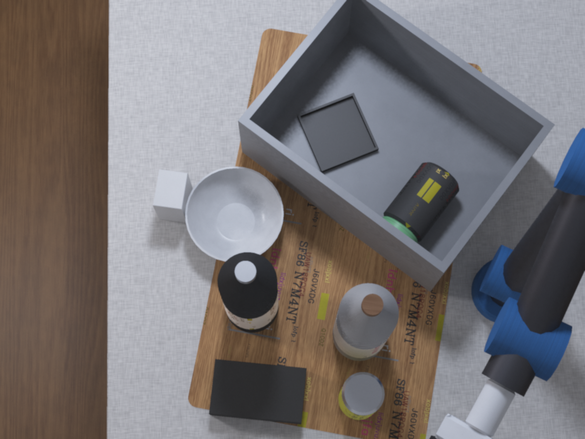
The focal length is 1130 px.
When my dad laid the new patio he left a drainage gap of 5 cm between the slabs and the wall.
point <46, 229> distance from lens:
257 cm
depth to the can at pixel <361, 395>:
173 cm
